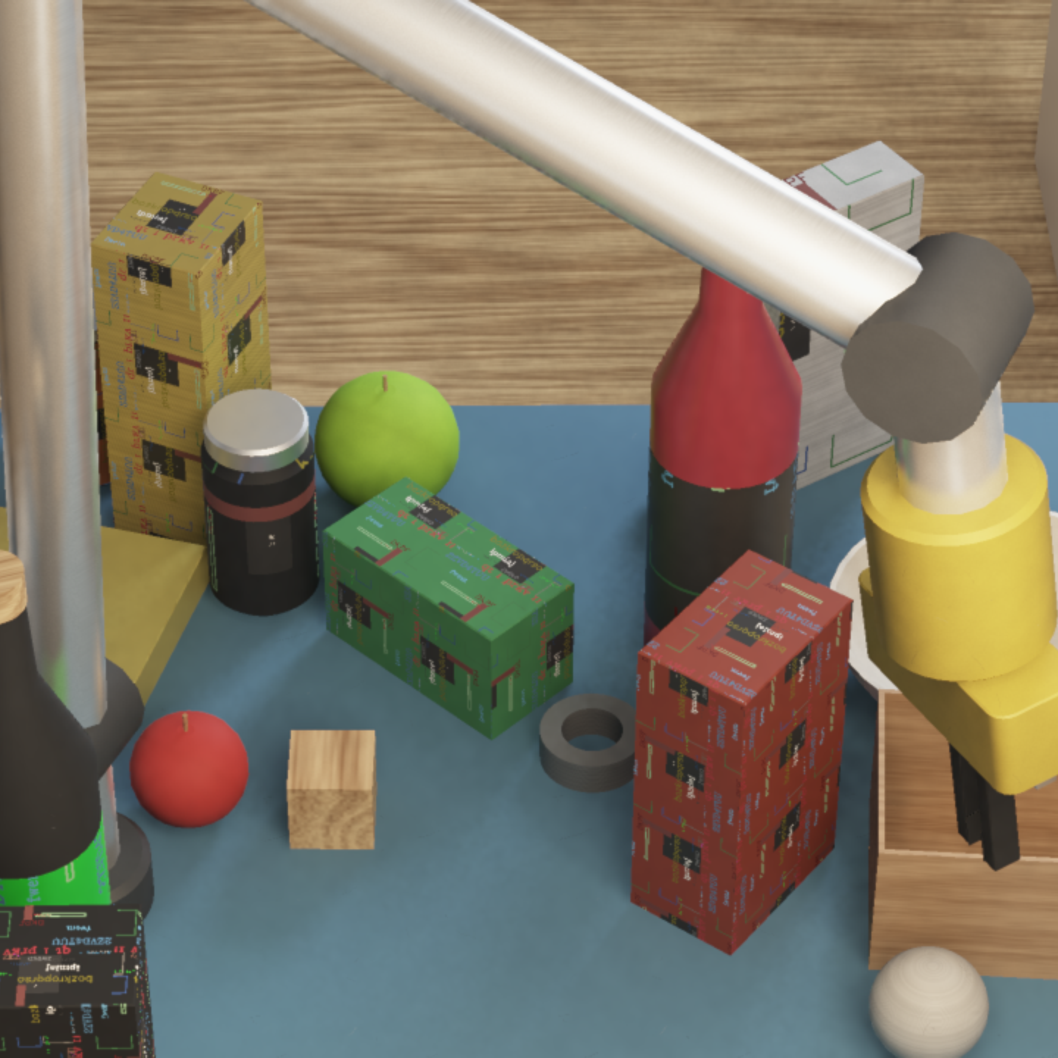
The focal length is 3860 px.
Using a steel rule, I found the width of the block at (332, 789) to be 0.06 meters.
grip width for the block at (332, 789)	0.06 meters
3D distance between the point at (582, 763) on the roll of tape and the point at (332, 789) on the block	0.18 meters
